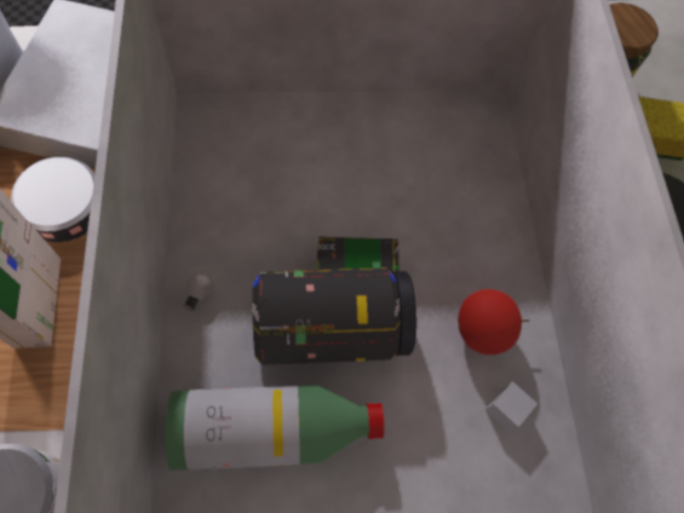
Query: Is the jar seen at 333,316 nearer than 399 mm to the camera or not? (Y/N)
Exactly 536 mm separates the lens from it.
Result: N.
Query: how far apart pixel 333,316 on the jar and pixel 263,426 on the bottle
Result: About 107 mm.
